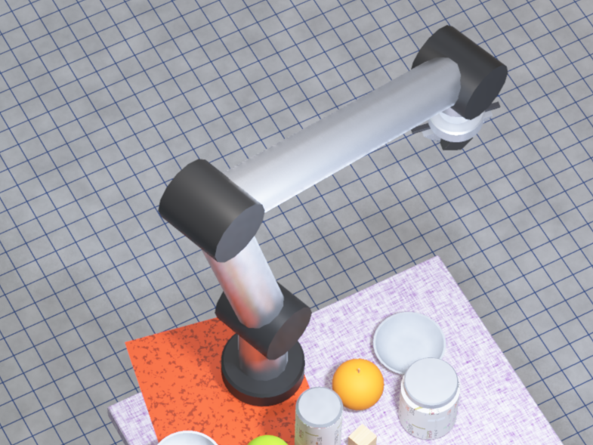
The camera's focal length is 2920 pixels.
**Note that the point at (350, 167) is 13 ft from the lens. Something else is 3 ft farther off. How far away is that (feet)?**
16 ft

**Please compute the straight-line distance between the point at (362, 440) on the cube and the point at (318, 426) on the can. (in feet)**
0.3 ft

